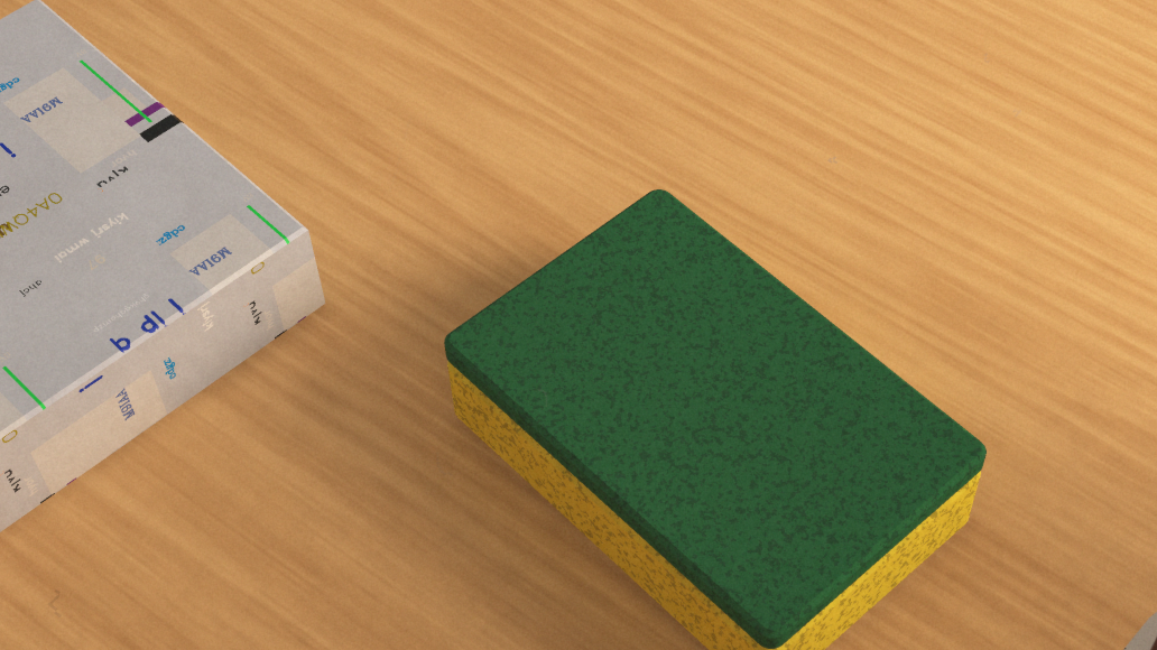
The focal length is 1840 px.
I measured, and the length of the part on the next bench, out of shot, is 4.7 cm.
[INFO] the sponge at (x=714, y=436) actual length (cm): 9.2
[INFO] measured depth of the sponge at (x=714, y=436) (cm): 33.9
